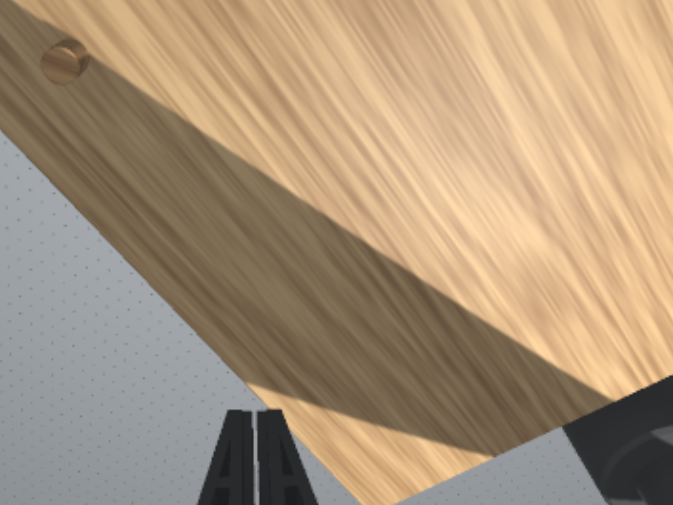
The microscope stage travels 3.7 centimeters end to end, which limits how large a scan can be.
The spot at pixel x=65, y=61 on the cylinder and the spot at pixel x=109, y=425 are 151.8 centimeters apart.
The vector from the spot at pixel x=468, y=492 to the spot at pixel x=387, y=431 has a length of 154.8 centimeters.
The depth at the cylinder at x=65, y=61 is 27.1 centimeters.
